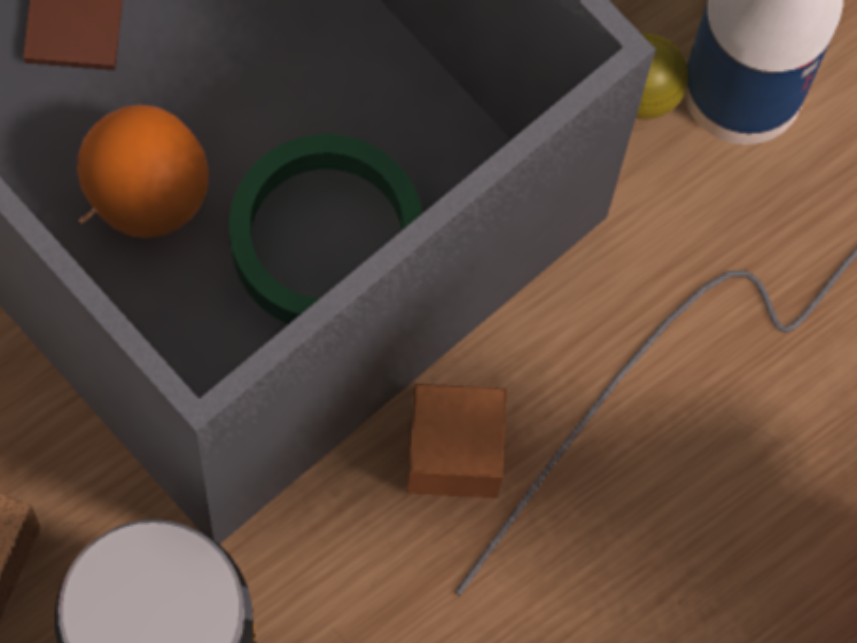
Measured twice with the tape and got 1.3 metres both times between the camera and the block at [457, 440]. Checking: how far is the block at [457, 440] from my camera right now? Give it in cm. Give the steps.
Distance = 130.0 cm (your figure)
Answer: 130.0 cm
